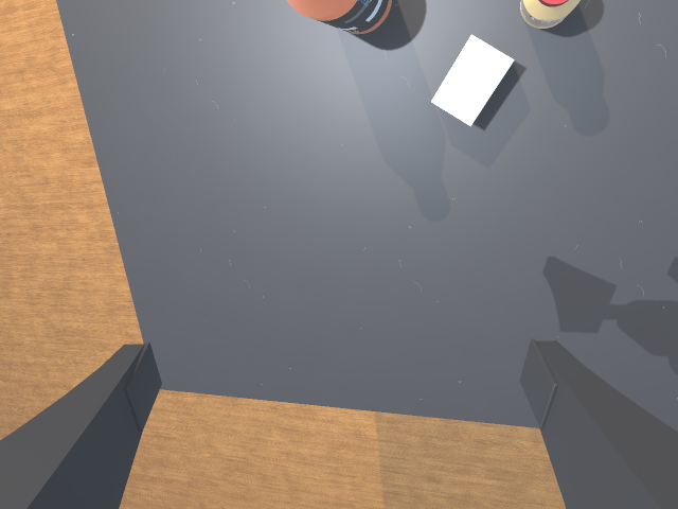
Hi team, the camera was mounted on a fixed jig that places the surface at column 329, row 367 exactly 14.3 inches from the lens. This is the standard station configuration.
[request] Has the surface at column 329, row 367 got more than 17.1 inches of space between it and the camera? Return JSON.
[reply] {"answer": false}
